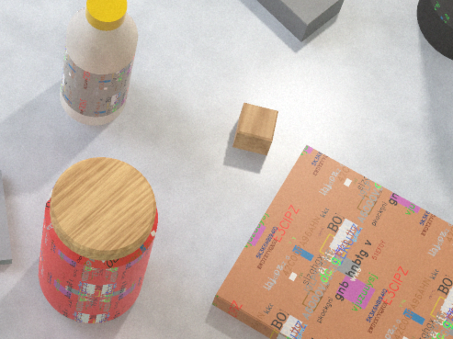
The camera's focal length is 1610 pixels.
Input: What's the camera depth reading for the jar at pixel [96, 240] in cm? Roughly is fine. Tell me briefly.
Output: The camera is 109 centimetres from the jar at pixel [96, 240].
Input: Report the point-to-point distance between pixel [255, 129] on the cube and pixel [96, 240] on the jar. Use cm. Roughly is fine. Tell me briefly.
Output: Close to 22 centimetres.
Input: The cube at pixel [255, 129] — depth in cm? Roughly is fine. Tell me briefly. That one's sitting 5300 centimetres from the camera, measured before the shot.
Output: I think there's been a mix-up: it looks like 125 centimetres, not 5300 centimetres.
